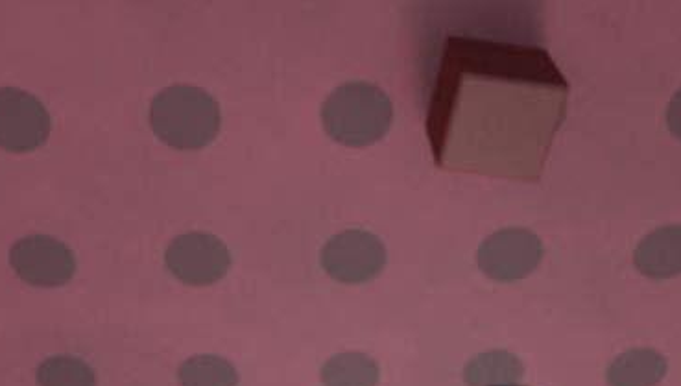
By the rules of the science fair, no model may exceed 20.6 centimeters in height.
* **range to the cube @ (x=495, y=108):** 25.5 centimeters.
